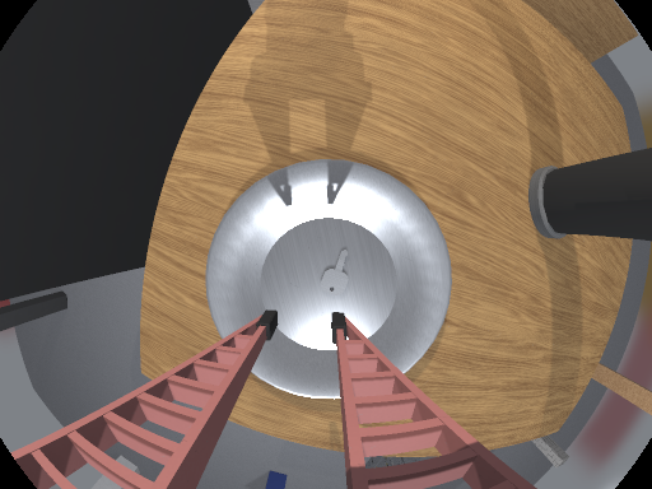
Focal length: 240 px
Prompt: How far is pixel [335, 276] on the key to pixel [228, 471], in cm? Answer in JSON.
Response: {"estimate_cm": 206.8}

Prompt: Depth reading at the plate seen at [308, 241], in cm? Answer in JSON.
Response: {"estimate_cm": 20.3}

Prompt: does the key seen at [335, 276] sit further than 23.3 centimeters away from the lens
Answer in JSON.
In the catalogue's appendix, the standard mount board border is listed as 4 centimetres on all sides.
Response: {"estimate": false}

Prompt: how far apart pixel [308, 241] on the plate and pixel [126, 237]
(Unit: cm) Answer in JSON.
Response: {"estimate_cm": 56.6}

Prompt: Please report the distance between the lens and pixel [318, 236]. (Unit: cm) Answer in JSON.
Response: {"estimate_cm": 20.3}

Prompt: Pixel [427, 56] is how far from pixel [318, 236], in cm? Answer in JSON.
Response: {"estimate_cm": 24.3}

